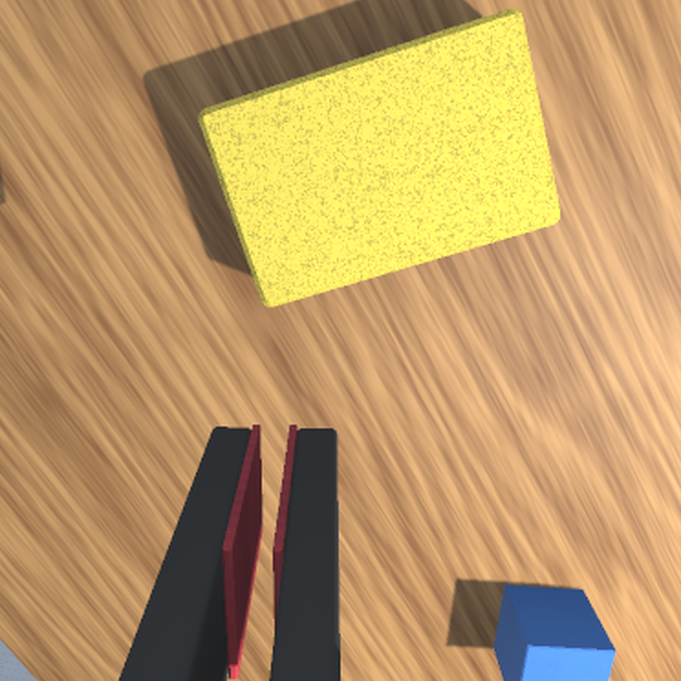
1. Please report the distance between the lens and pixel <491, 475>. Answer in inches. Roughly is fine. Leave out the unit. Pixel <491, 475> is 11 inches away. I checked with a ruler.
11
